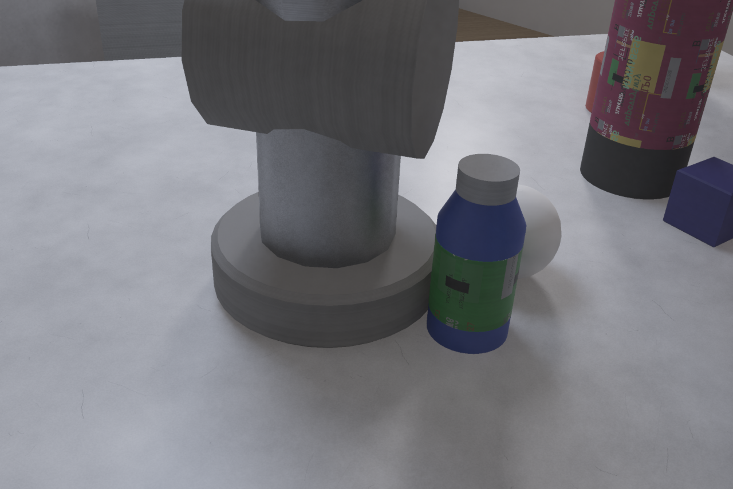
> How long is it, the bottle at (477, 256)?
10.6 cm.
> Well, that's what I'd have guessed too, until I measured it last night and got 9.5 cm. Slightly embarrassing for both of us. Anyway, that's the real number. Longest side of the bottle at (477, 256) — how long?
9.5 cm.
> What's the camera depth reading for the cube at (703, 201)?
45.2 cm.
